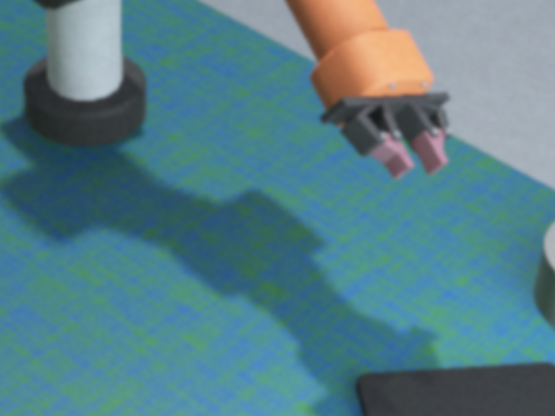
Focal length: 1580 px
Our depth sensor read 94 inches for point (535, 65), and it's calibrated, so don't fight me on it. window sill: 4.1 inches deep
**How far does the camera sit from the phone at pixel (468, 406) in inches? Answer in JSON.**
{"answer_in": 33.7}

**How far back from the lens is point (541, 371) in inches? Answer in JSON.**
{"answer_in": 34.6}

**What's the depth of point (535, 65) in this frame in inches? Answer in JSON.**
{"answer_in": 94}

